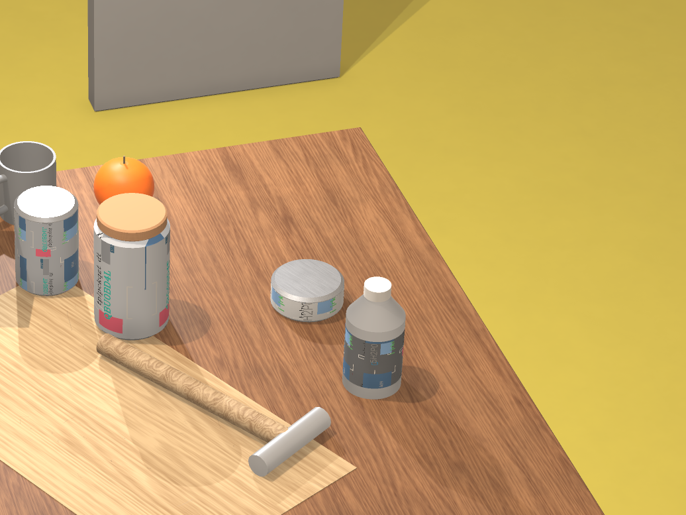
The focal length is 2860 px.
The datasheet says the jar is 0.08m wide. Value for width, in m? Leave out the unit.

0.08

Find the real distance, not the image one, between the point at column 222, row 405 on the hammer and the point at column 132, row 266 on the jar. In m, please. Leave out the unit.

0.18

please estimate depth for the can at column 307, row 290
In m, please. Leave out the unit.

3.12

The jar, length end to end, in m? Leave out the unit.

0.16

